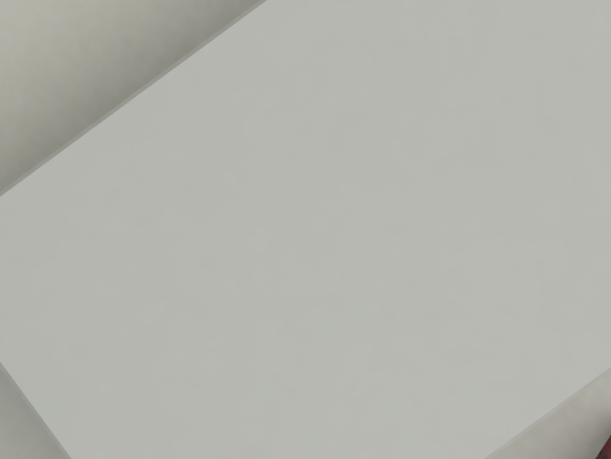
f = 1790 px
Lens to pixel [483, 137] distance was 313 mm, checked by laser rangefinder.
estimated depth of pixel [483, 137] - 313 mm
